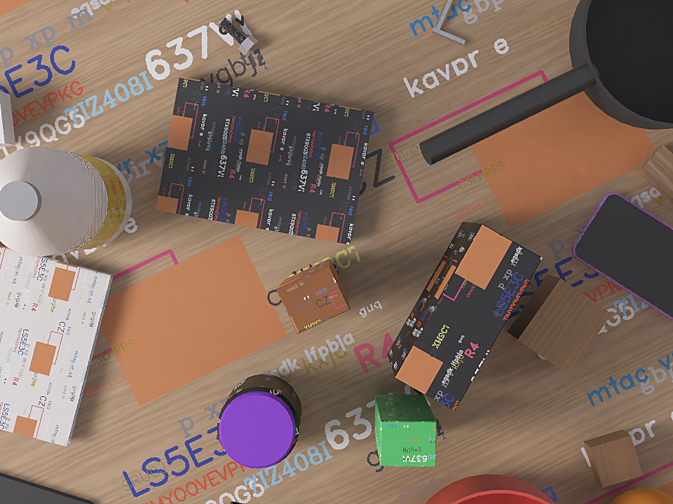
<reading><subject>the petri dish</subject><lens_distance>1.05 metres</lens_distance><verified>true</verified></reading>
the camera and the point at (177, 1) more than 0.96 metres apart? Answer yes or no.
yes

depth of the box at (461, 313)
approx. 1.25 metres

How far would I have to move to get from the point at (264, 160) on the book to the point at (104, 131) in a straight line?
approx. 0.16 metres

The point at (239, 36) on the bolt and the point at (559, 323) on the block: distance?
approx. 0.4 metres

